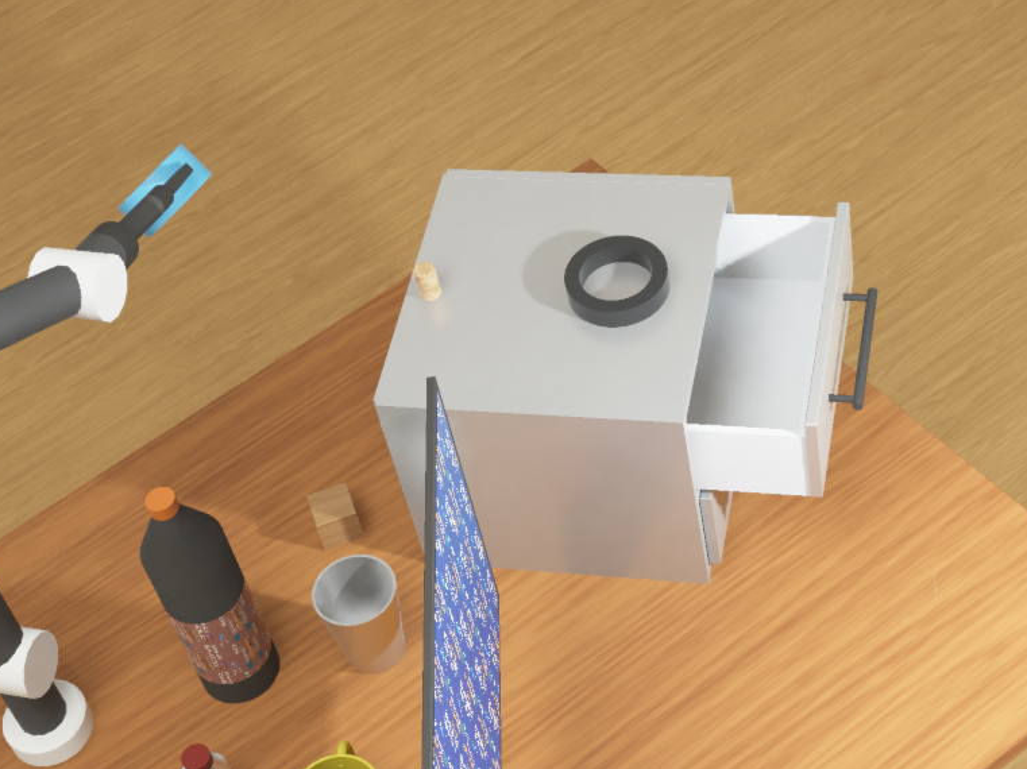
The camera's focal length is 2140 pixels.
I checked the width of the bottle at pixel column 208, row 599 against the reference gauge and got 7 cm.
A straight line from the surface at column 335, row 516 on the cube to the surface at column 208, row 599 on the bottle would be 21 cm long.
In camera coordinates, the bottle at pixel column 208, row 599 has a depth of 177 cm.
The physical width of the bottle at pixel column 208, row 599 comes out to 7 cm.
